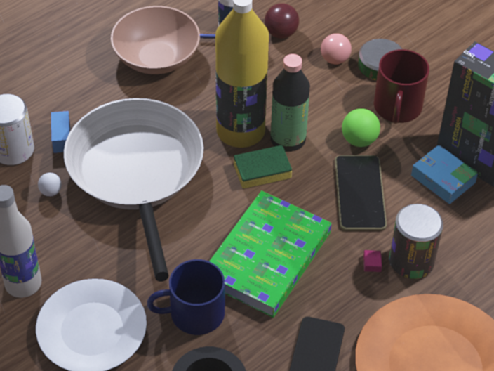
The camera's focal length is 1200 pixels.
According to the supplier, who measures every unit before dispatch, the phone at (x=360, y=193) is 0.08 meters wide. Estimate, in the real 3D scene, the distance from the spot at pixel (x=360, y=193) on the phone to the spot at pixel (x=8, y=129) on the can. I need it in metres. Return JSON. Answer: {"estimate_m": 0.63}
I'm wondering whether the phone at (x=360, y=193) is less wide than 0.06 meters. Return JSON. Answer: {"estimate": false}
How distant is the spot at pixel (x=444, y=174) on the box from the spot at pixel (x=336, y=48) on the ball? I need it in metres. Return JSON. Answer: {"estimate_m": 0.34}
